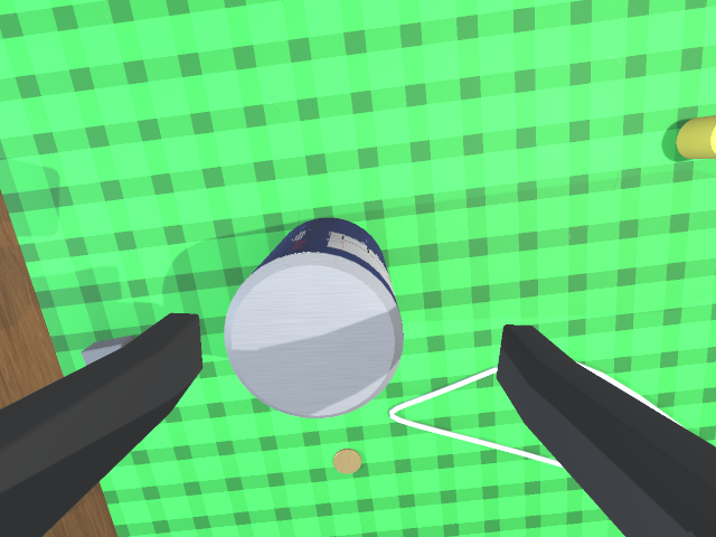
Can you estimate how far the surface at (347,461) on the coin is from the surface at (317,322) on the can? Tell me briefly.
Roughly 7.4 in in a straight line.
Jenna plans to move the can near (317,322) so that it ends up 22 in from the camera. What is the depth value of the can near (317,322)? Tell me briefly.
It's roughly 6.5 in from the lens.
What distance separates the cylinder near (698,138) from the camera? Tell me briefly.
I'd estimate 9.3 in.
